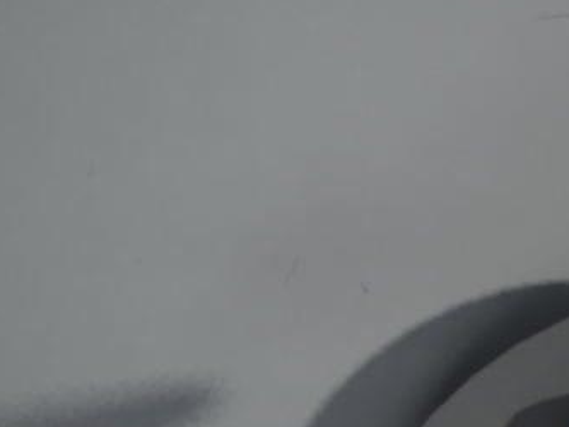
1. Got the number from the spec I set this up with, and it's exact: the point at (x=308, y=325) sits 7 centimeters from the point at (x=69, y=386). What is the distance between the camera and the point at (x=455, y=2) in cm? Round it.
15 centimeters.
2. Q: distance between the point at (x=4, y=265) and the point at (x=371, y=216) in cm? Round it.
Straight line: 10 centimeters.
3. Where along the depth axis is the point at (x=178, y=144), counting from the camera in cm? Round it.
It's 16 centimeters away.
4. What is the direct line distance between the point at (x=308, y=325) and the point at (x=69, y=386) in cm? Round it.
7 centimeters, going by the figure you gave.
